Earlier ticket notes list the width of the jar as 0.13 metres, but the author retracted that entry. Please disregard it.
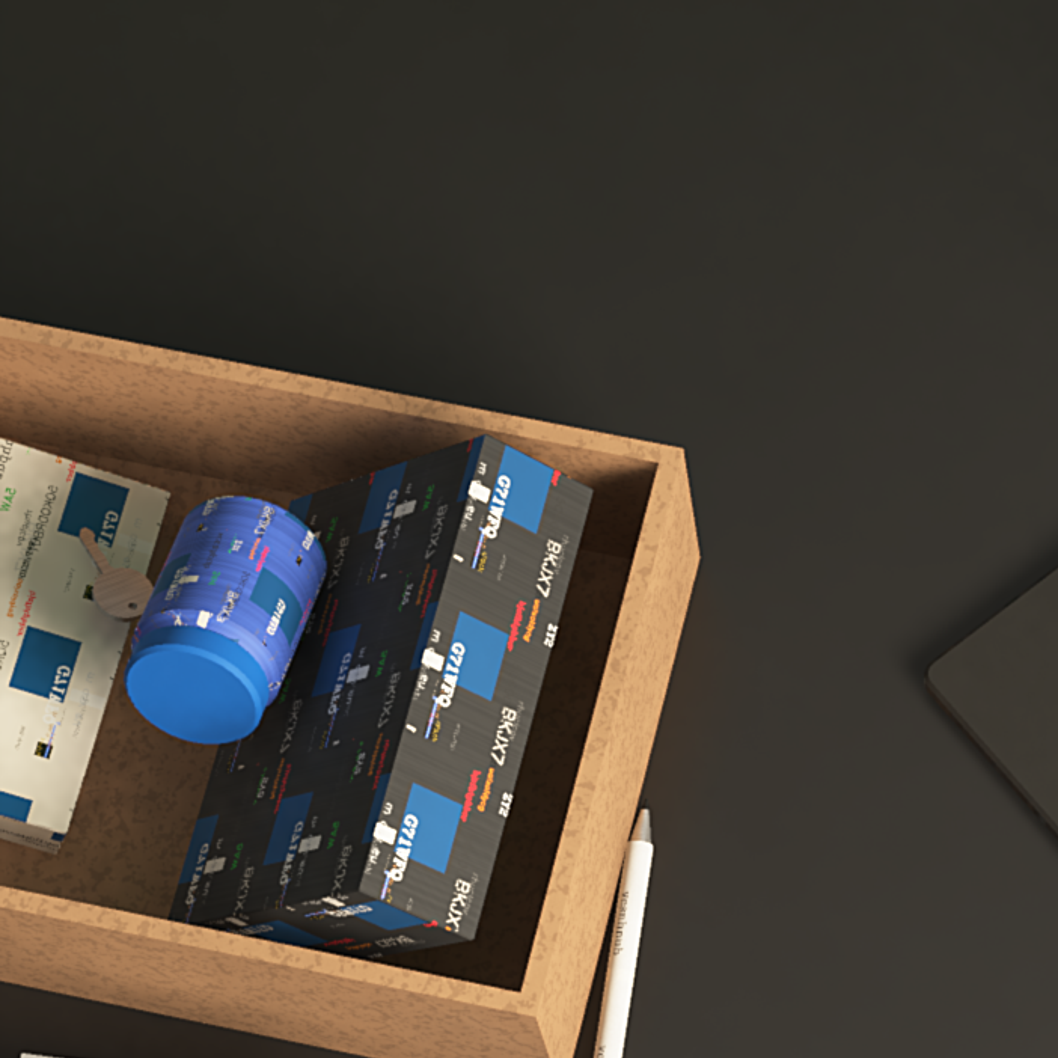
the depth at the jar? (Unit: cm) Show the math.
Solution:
True size ≈ 6.4 cm
Opposite edges: (153, 588), (292, 650)
Size in pixels = sqrt((292 - 153)^2 + (650 - 588)^2) = 152 px
Focal length ≈ 4280 px
Depth = focal length * true size / size in pixels = 4280 * 6.4 / 152 = 180.2 cm
